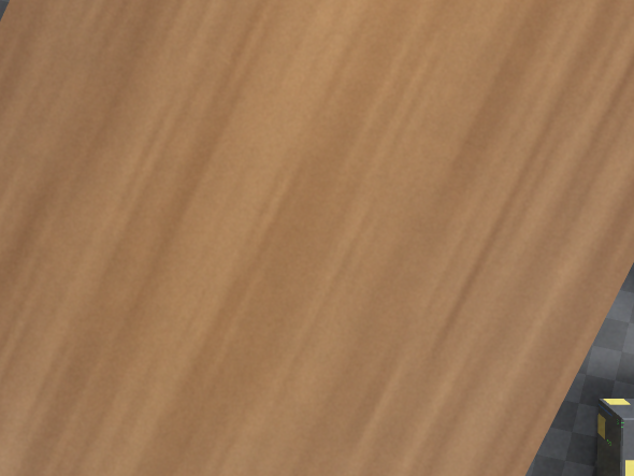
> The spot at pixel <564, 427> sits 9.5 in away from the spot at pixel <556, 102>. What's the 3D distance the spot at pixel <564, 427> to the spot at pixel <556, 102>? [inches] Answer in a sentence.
I get 9.5 in.
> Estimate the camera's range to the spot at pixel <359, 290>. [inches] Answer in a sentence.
It's 7.3 in away.
